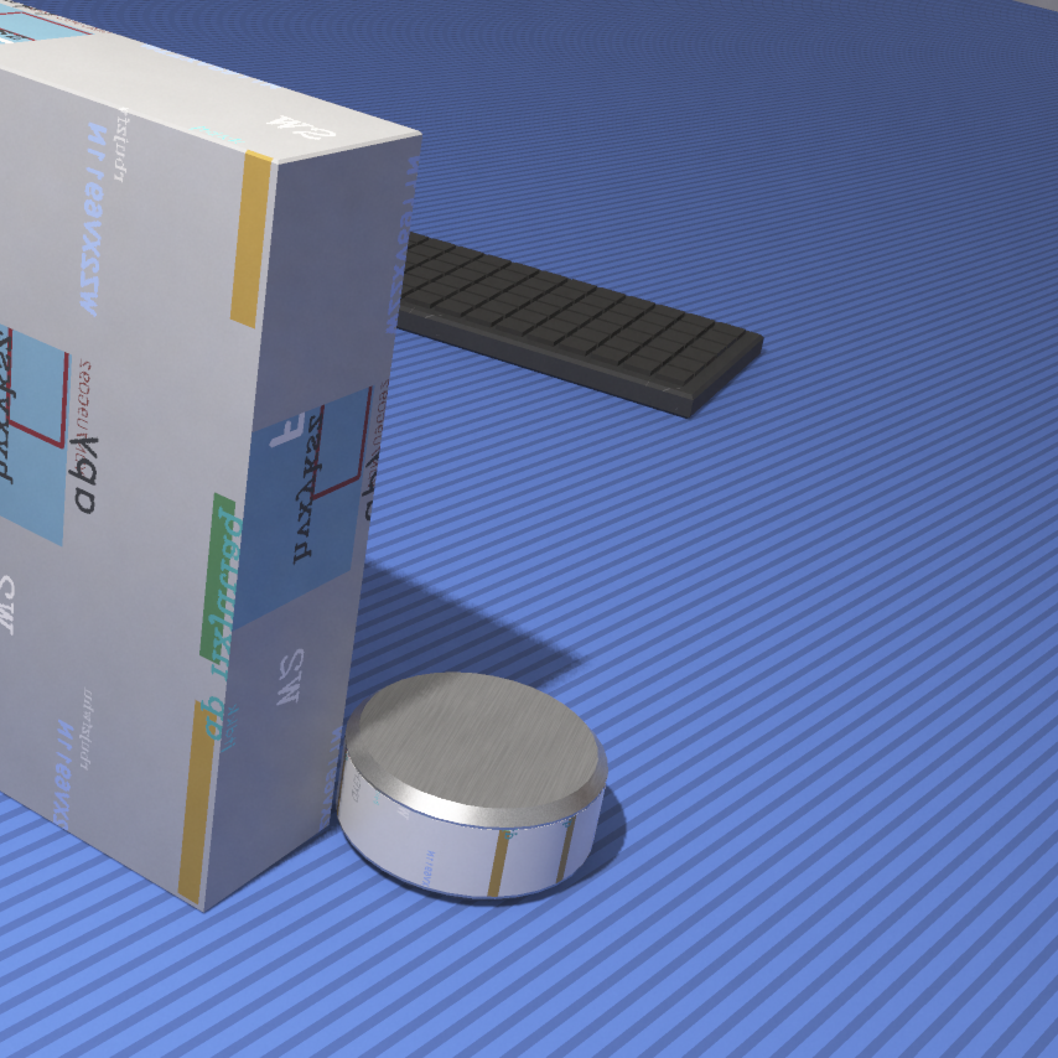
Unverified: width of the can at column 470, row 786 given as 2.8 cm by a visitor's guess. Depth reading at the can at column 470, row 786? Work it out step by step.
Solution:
Physical span: about 8.2 cm
Edge pixels: (341, 760), (598, 812)
Span in the image = sqrt((598 - 341)^2 + (812 - 760)^2) = 262 px
Focal length: about 1750 px
Depth = focal length * physical span / span in the image = 1750 * 8.2 / 262 = 54.8 cm
